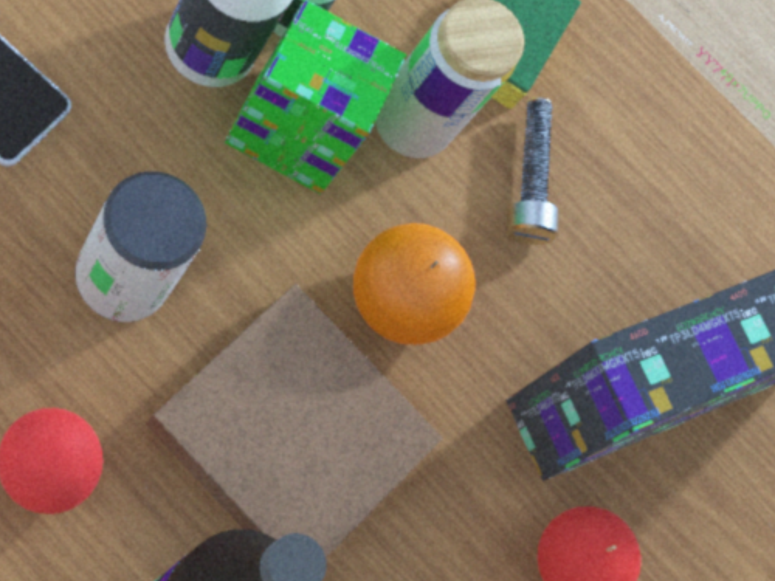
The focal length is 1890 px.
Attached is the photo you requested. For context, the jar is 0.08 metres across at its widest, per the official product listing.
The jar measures 0.08 metres across.
